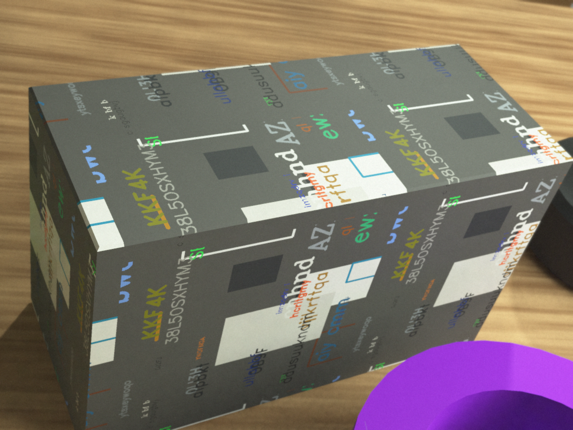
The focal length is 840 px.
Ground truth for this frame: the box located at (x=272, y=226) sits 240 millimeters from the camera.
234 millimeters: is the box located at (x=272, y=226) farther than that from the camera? Yes.
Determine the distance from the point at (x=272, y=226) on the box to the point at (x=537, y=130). 113 millimeters.
